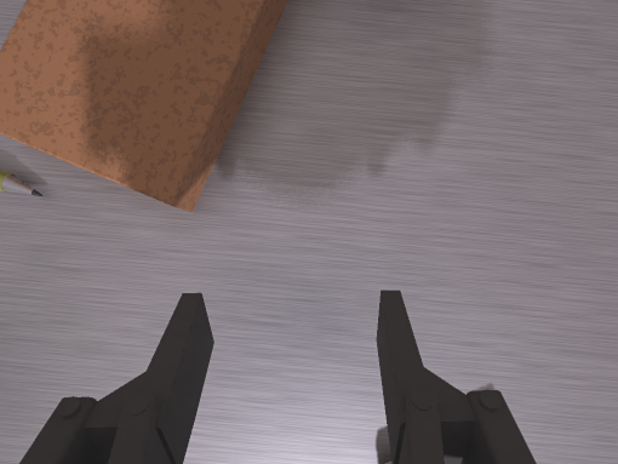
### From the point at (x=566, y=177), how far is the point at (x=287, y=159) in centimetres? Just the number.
12.4

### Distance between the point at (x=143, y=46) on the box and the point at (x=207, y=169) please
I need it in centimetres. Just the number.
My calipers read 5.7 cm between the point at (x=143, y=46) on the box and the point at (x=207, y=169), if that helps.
5.7

